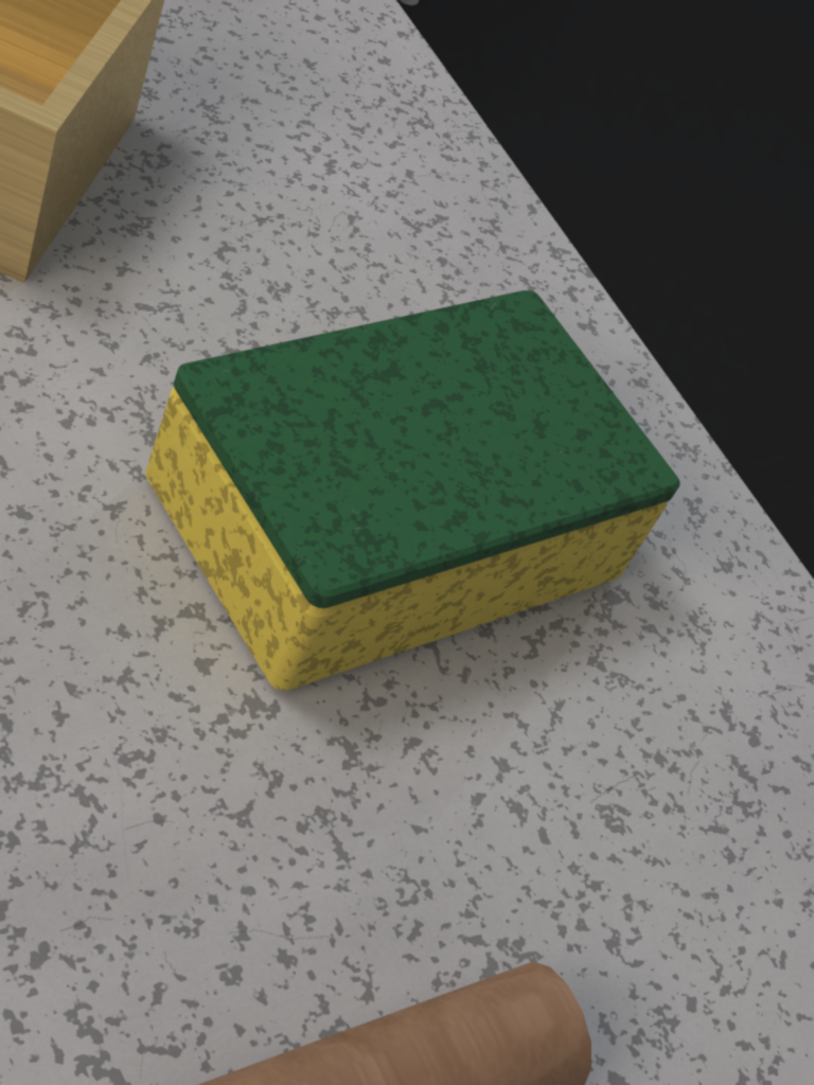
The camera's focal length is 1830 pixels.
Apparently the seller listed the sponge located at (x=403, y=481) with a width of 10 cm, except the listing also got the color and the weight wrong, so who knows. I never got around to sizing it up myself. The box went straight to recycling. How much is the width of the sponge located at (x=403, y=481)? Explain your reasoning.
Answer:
Distance from the camera ≈ 41.0 cm
Endpoints: (360, 325), (463, 629)
Size in the image = √((463 − 360)² + (629 − 325)²) = 321 px
Real size = distance from the camera × size in the image / focal length = 41.0 × 321 / 1830 = 7.2 cm
